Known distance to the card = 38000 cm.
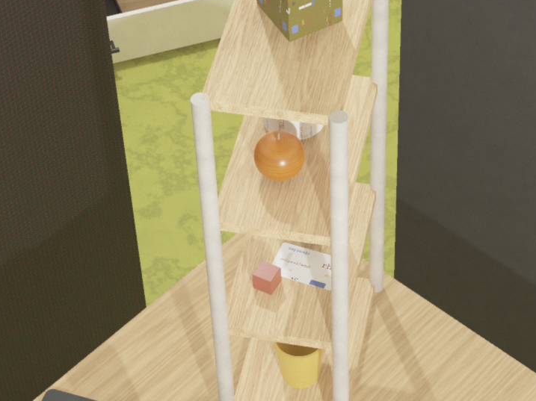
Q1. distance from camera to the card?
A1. 38000 cm can't be right. It looks like about 217 cm.

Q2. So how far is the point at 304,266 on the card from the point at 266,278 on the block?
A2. 7 cm

